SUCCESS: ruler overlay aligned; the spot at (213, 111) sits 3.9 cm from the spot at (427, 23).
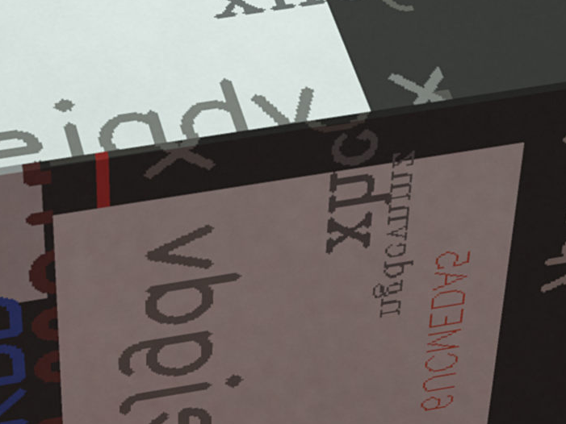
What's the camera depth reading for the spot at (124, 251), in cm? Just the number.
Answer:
39.7
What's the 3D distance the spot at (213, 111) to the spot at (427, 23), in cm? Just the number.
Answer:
3.9
